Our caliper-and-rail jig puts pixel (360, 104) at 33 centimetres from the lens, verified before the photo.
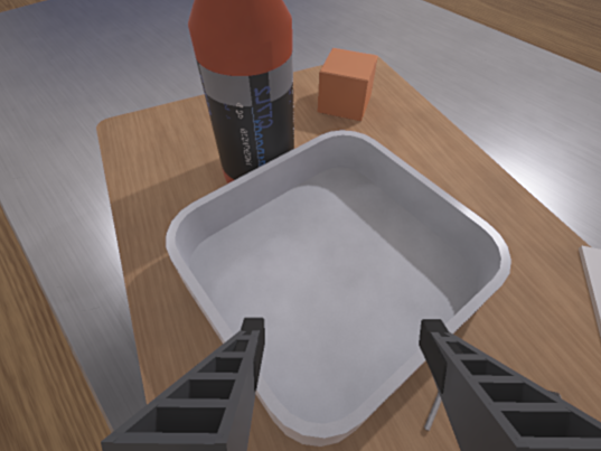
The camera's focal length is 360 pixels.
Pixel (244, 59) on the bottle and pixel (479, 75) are 31 centimetres apart.
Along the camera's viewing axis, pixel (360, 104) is 33 centimetres out.
